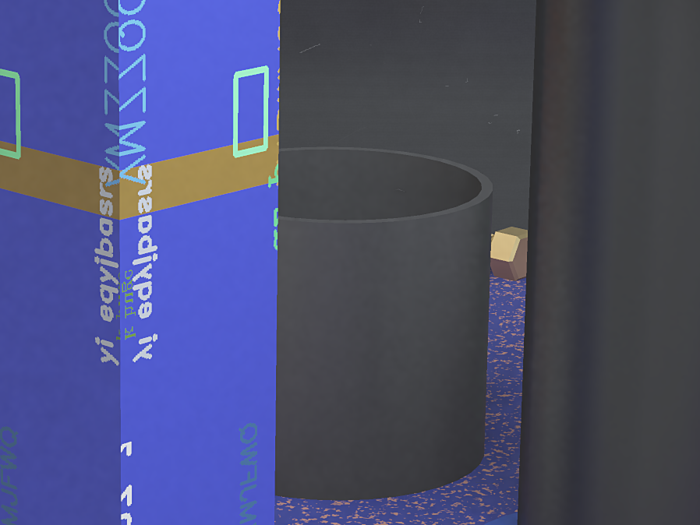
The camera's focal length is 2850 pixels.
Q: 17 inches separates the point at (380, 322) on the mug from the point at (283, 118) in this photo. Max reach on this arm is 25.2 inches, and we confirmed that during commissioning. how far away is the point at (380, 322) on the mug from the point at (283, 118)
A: 17 inches
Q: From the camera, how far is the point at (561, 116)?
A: 20 inches
